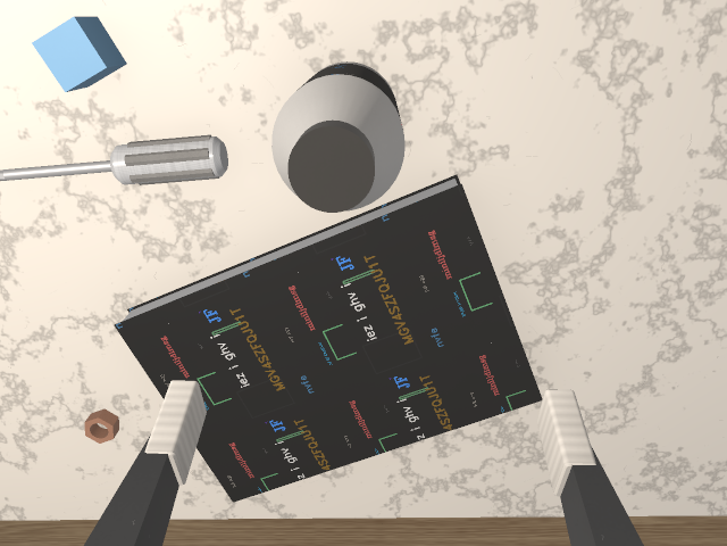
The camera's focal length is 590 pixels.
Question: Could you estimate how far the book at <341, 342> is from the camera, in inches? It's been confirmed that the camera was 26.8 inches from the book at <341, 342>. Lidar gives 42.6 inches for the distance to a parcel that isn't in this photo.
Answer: 26.8 inches.

